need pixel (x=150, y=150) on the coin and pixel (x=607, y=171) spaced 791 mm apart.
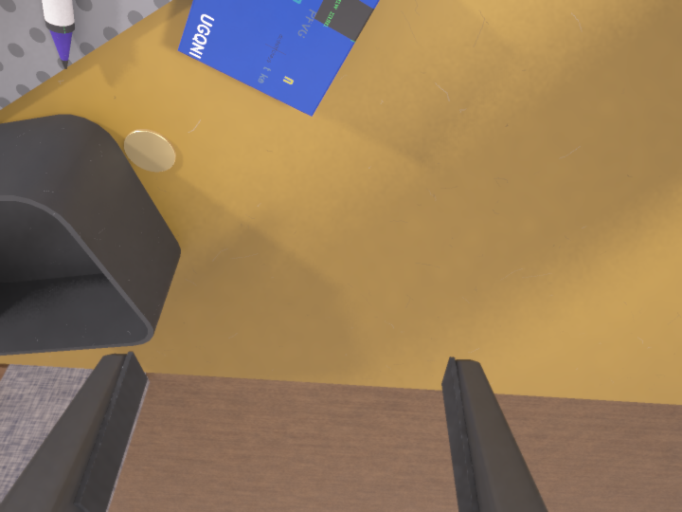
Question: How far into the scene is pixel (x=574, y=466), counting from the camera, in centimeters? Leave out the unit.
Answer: 216.1

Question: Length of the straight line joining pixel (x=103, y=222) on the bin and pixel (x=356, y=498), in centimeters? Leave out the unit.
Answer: 268.4

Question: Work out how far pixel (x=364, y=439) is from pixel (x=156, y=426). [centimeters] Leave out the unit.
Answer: 83.6

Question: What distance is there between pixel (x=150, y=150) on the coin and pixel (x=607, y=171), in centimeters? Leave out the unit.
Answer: 23.7

